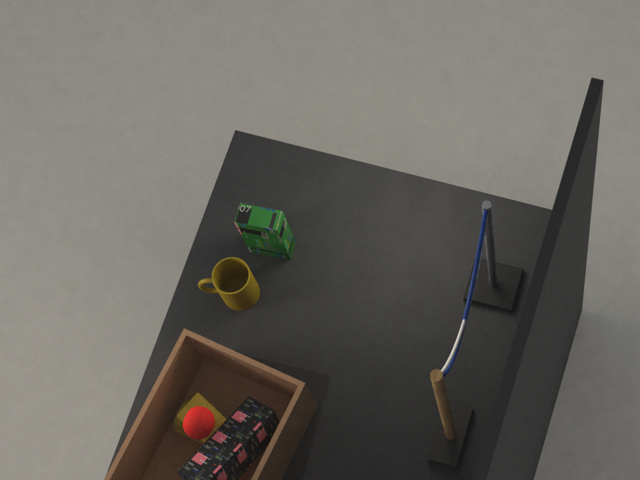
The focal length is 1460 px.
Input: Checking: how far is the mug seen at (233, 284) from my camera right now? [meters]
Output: Around 2.97 m.
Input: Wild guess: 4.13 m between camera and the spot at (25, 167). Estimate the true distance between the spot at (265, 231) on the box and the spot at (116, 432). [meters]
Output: That's roughly 0.95 m.
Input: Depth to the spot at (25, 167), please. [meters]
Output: Roughly 3.84 m.
